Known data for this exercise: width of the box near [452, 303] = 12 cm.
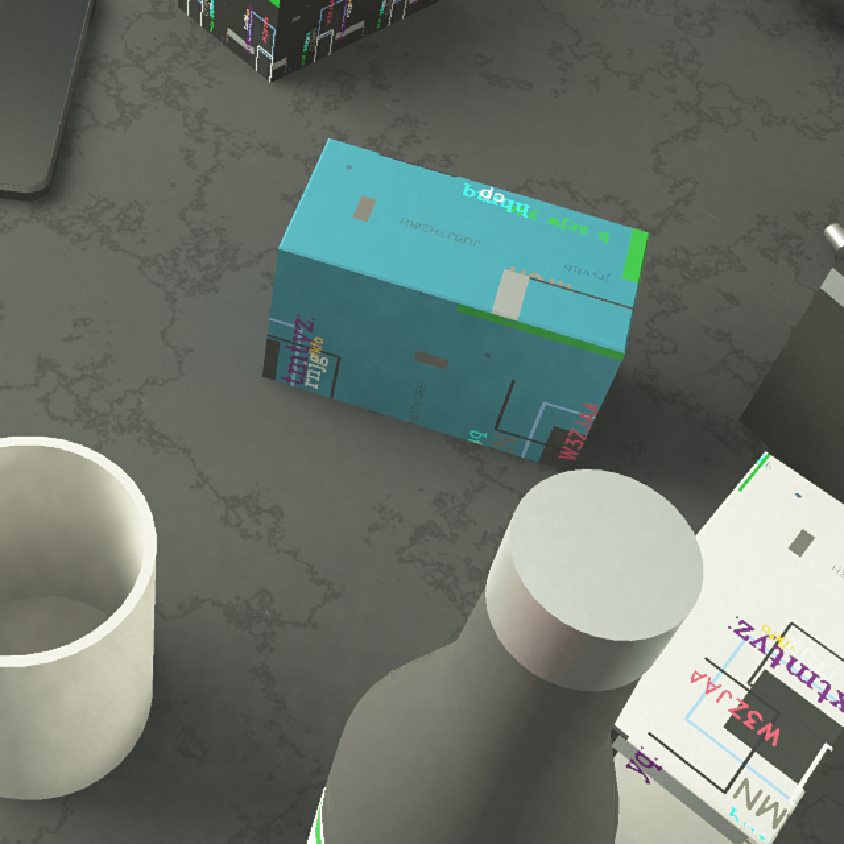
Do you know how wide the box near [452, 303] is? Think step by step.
True size = 12.0 cm (from the question)
So the width is 12.0 cm.
